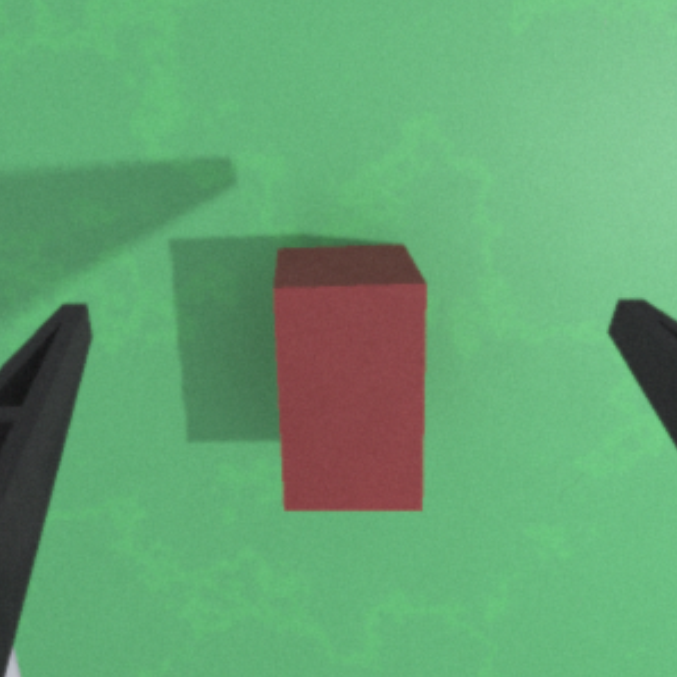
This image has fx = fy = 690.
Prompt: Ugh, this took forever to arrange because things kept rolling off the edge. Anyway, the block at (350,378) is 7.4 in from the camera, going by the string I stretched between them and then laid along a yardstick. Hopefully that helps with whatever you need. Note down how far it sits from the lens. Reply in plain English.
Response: The depth is 7.4 in.

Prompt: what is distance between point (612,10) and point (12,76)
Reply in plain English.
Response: 6.8 in

